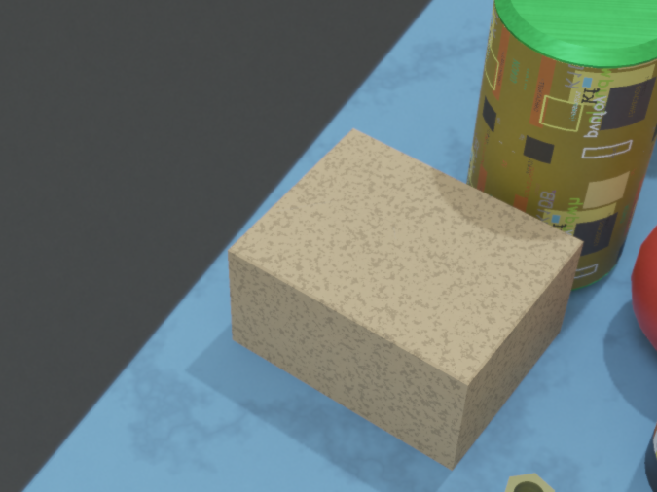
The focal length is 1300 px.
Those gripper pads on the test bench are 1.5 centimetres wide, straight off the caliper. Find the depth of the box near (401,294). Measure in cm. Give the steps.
Real size ≈ 11.2 cm
Edge pixels: (270, 209), (533, 365)
Size in pixels = sqrt((533 - 270)^2 + (365 - 209)^2) = 306 px
Depth = focal length * real size / size in pixels = 1300 * 11.2 / 306 = 47.6 cm
